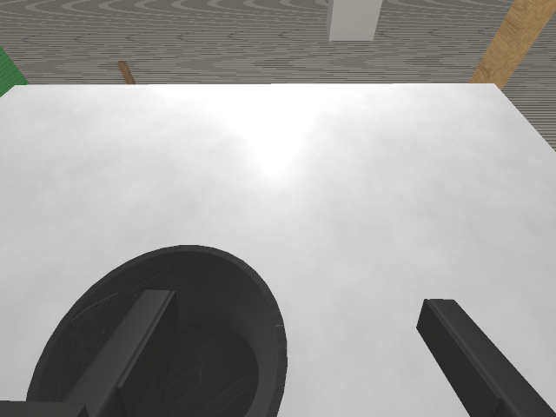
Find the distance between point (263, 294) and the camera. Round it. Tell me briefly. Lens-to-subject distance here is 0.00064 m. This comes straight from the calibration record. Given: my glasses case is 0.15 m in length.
That 0.00064 m doesn't fit this picture. I'd estimate 0.1 m.
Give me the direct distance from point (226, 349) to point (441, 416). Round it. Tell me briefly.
About 0.12 m apart.
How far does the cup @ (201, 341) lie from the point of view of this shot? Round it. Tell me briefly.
That's 0.16 m.
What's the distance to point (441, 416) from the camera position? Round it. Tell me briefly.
0.14 m from the camera.
